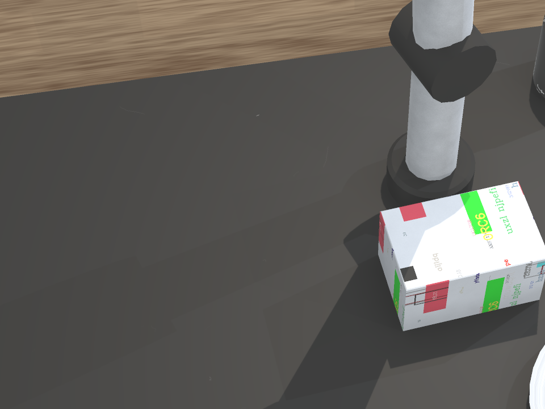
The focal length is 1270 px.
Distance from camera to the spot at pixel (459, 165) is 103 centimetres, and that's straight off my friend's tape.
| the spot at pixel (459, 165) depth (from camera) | 103 centimetres |
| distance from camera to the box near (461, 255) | 95 centimetres |
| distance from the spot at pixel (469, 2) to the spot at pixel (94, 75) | 53 centimetres |
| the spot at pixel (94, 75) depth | 129 centimetres |
